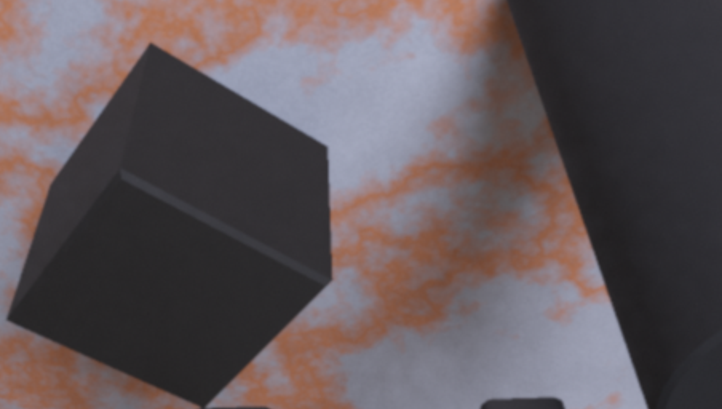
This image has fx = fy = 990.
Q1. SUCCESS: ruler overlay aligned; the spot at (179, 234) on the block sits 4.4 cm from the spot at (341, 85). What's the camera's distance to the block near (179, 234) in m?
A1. 0.142 meters

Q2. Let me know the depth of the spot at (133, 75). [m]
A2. 0.161 meters

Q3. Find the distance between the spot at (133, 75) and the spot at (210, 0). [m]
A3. 0.018 meters

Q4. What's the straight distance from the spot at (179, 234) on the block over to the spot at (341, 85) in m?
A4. 0.044 meters

